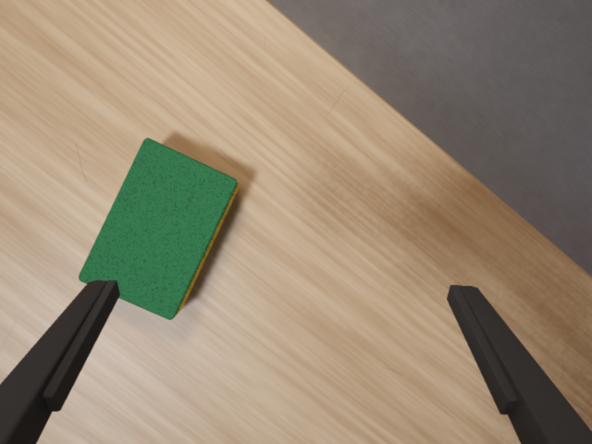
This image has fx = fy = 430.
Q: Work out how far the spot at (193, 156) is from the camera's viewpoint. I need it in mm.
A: Roughly 313 mm.
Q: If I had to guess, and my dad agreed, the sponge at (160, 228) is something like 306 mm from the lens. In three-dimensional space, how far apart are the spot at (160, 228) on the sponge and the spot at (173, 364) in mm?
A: Roughly 104 mm.
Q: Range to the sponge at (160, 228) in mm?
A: Roughly 278 mm.
